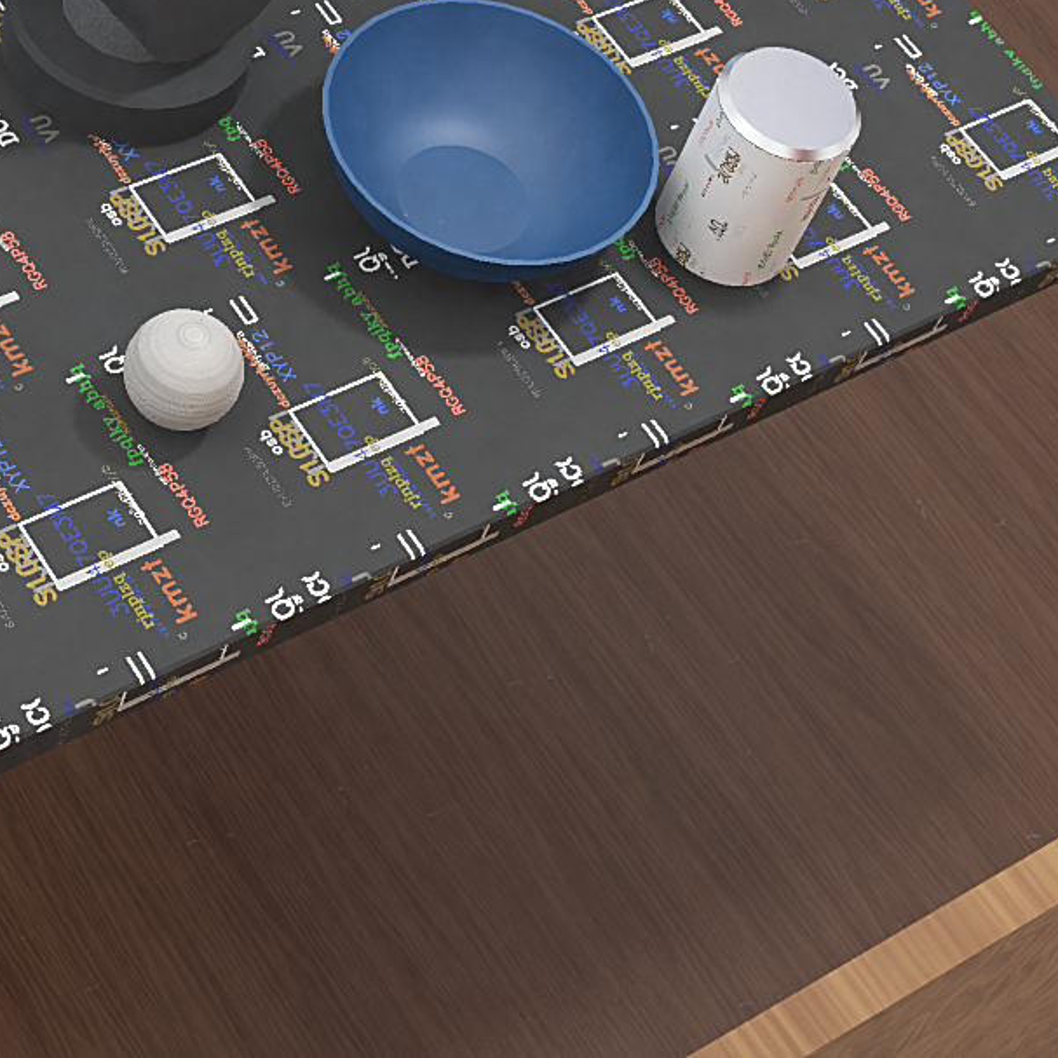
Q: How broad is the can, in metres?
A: 0.07m
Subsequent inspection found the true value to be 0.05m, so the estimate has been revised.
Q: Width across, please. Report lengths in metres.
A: 0.05m
